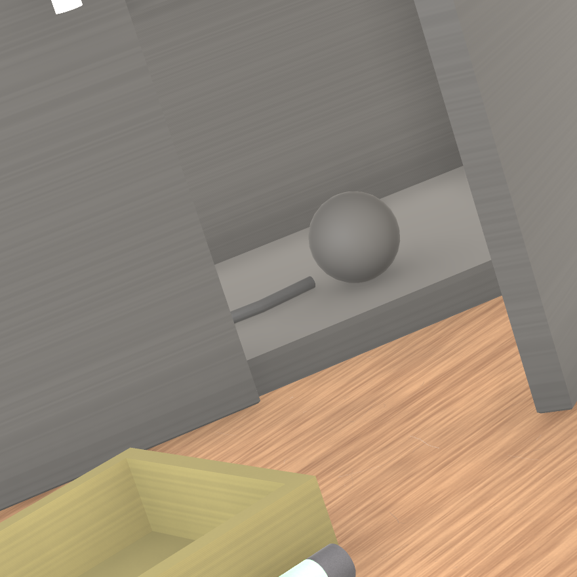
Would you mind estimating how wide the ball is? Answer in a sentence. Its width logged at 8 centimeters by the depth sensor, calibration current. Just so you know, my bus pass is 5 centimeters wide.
No need to estimate: it's 8 centimeters.

